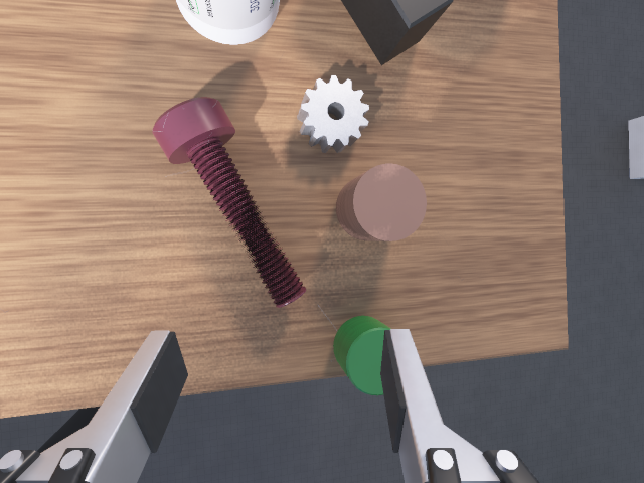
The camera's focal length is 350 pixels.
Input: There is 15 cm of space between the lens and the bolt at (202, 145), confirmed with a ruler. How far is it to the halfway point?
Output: It works out to 7.5 cm.
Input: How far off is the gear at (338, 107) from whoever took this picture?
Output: The camera is 17.4 cm from the gear at (338, 107).
